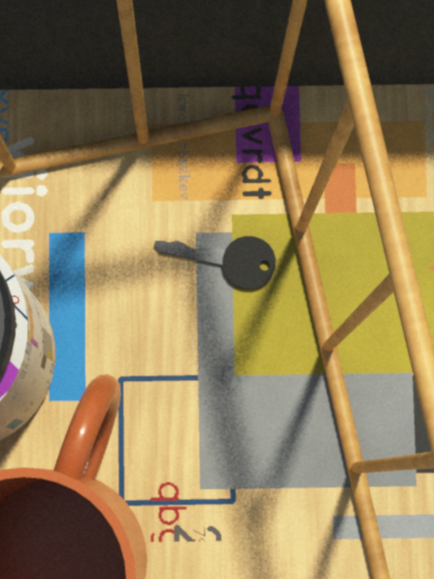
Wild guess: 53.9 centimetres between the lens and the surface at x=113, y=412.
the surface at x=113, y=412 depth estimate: 51 centimetres
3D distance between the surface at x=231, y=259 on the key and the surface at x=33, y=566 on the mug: 14.2 centimetres
